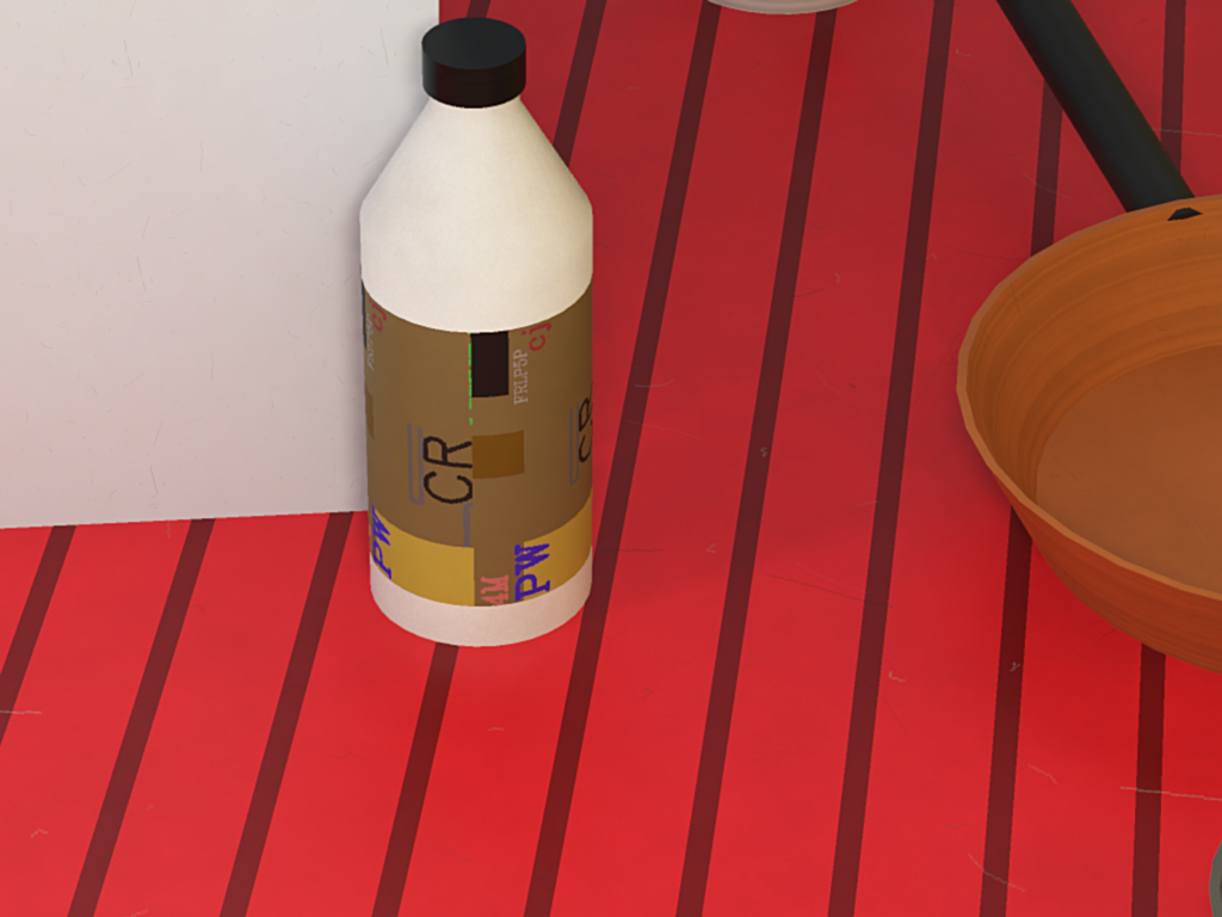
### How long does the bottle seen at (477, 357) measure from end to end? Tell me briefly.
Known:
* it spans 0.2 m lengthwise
0.2 m, as you mentioned.

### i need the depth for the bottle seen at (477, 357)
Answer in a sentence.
It's 1.45 m away.

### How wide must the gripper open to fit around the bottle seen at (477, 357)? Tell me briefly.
0.07 m wide.

